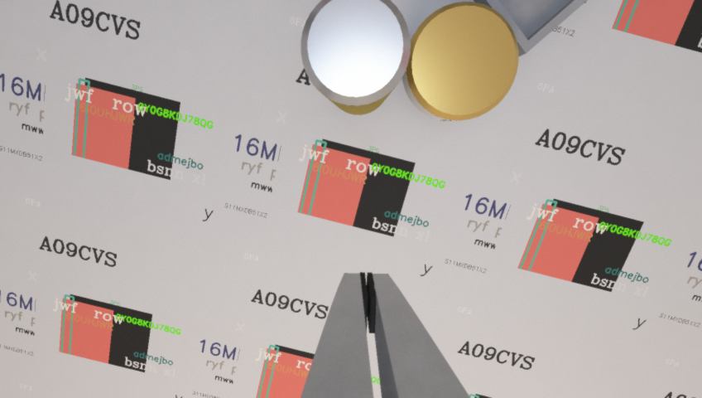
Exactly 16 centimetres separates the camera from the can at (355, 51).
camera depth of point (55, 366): 37 centimetres
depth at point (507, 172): 31 centimetres
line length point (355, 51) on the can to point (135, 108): 25 centimetres
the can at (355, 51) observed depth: 16 centimetres
